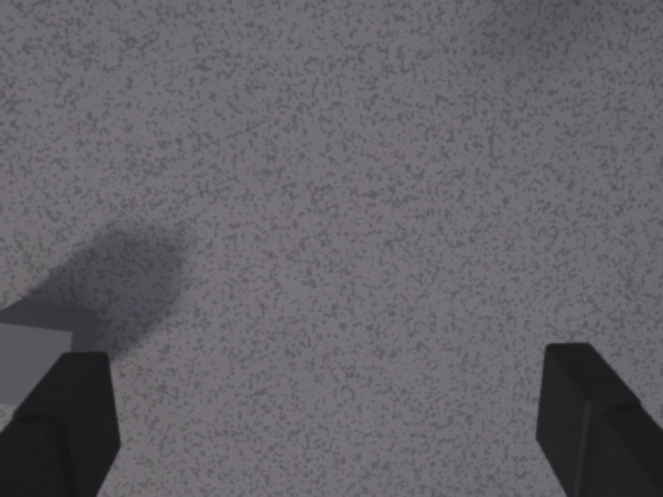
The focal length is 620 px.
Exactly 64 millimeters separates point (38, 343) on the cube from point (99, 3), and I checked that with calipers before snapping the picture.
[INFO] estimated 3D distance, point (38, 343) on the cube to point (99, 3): 64 millimeters
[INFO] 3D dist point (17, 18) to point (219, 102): 40 millimeters
